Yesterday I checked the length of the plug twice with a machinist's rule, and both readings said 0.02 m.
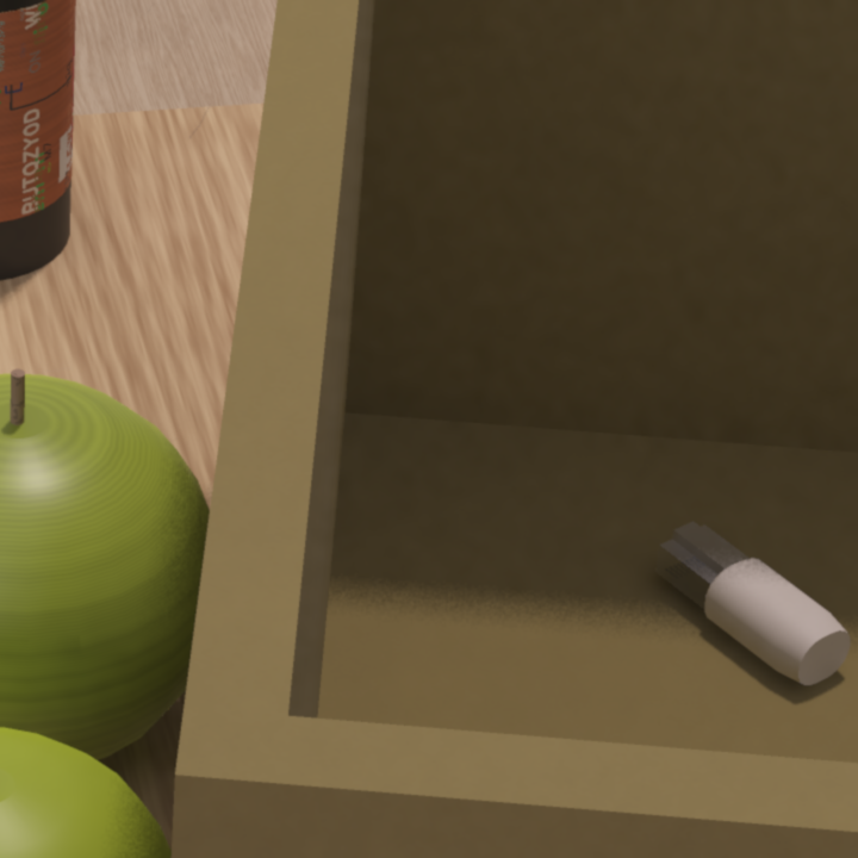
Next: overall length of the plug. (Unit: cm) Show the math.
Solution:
True size = 2.0 cm (as stated)
Answer: 2.0 cm
